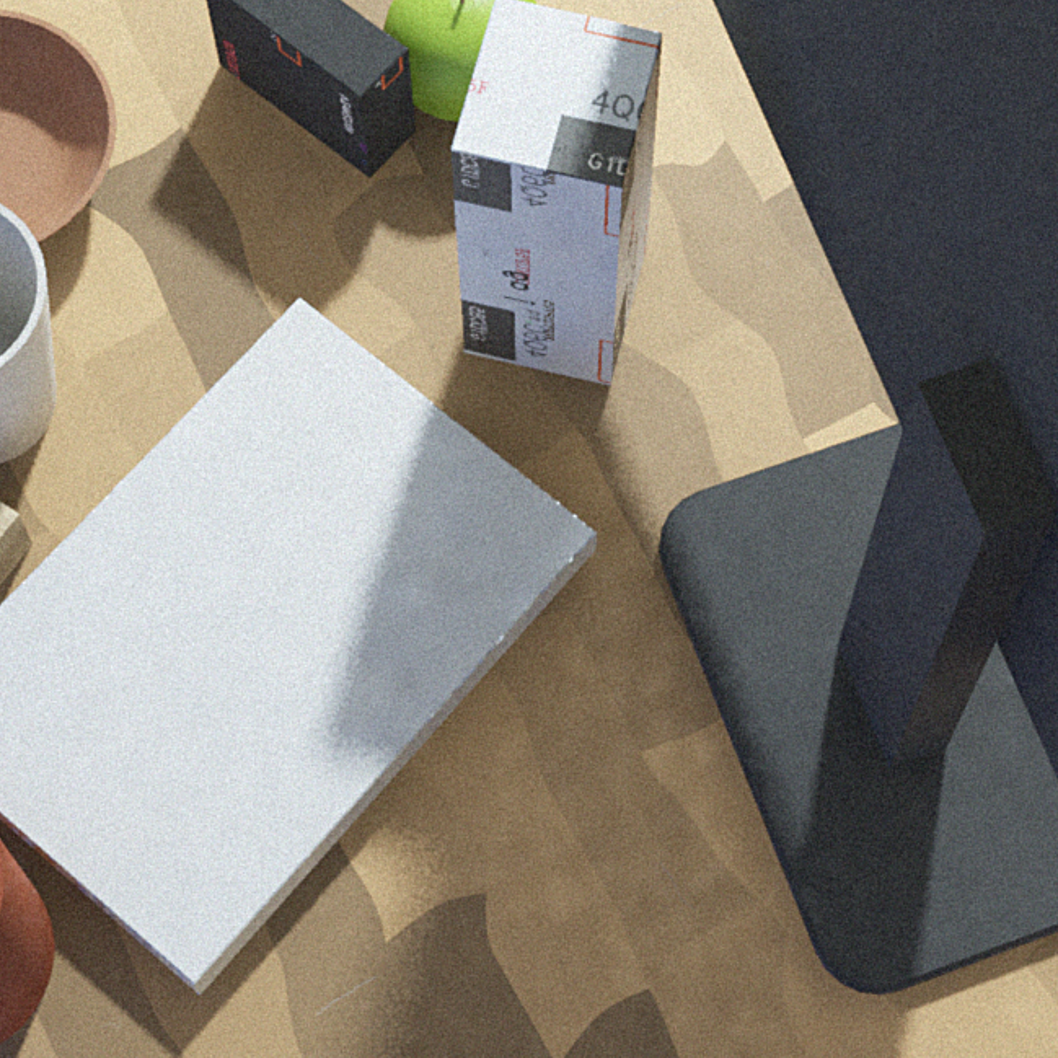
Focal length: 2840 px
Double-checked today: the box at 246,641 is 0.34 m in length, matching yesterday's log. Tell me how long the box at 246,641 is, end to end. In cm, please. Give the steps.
Real size: about 34.0 cm (given)
So the length is 34.0 cm.
